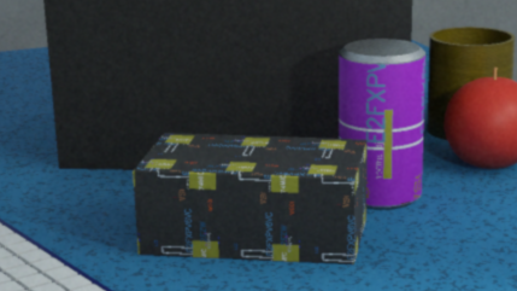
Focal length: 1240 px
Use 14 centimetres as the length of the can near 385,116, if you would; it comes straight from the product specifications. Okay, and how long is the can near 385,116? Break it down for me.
True size = 14.0 cm (given)
So the length is 14.0 cm.
